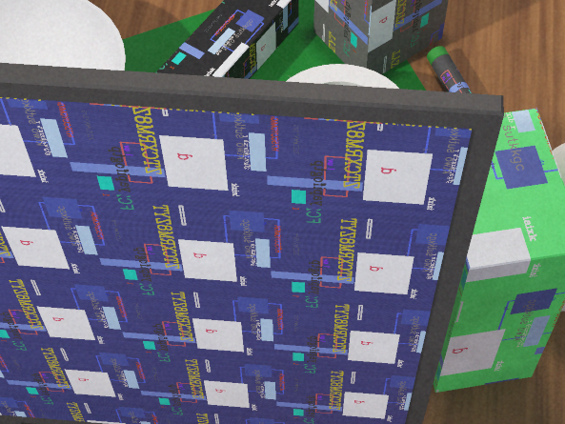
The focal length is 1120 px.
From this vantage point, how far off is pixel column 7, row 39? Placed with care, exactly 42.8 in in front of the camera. 42.8 in
